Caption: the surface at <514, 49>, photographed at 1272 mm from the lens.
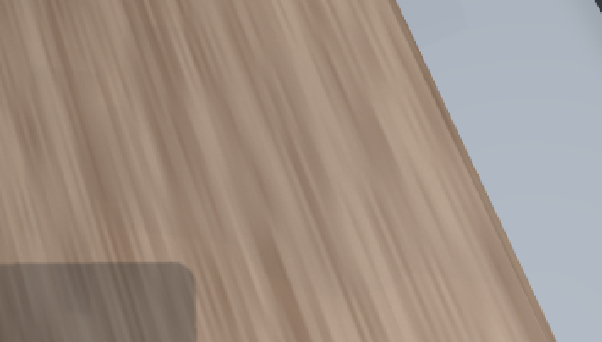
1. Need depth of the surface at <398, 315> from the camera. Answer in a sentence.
Seen from the camera, the surface at <398, 315> lies at a depth of 217 mm.
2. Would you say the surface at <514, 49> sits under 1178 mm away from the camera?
No
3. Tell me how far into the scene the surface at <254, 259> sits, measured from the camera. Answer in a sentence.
The distance from the camera to the surface at <254, 259> is 228 mm.
